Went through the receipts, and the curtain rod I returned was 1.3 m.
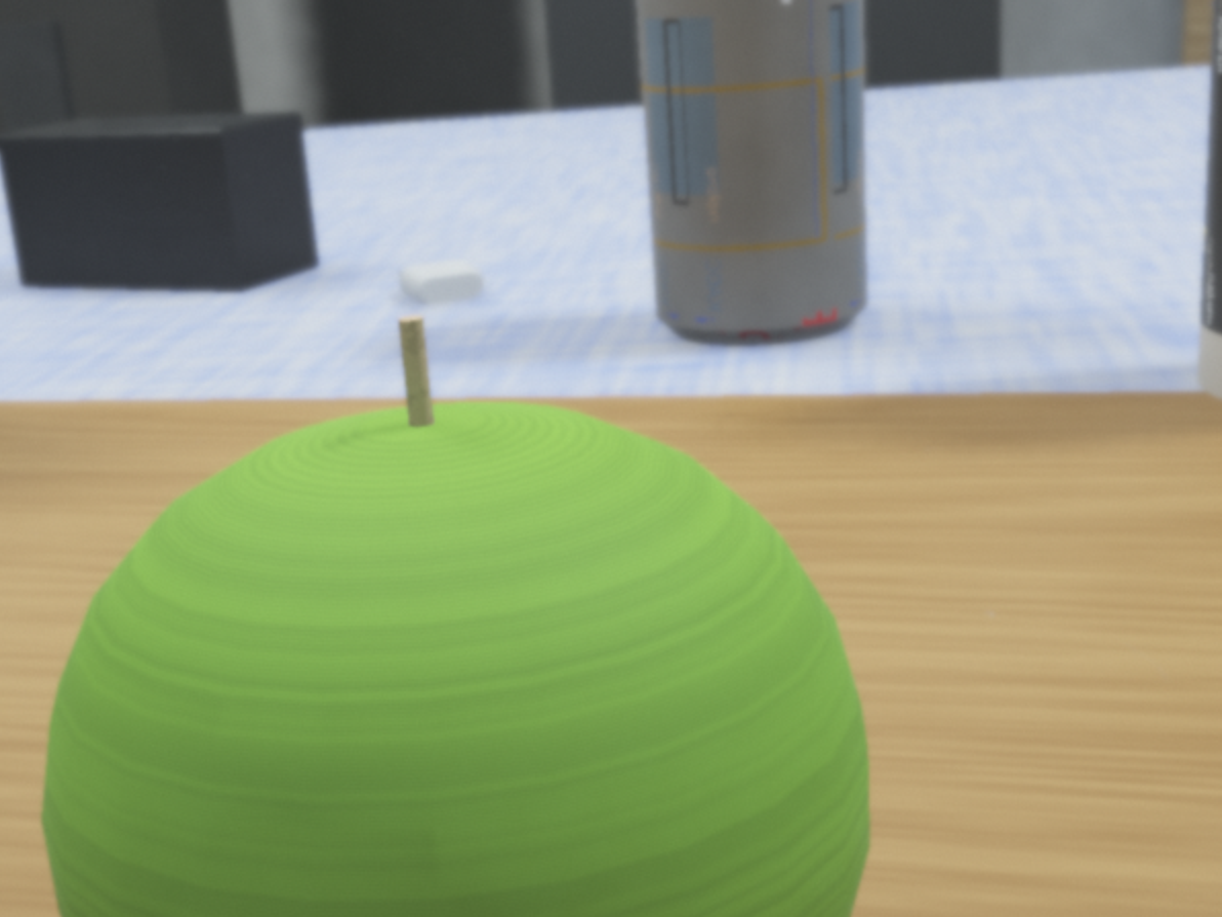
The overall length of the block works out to 0.123 m.
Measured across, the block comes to 0.064 m.
